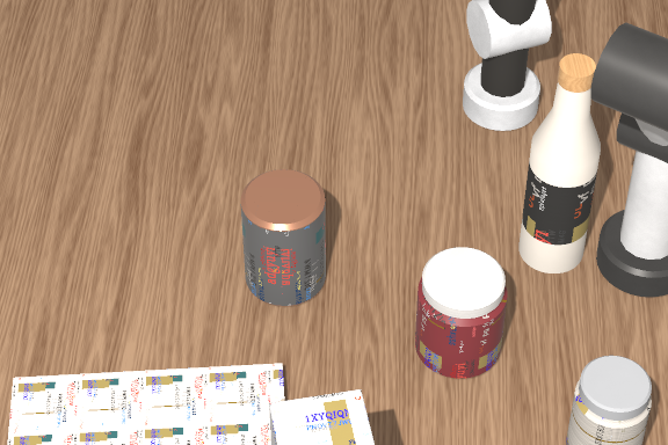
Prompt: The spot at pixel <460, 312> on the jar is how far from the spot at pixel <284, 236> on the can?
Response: 0.17m

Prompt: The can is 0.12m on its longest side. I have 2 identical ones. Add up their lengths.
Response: 0.24m

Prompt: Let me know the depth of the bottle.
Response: 1.33m

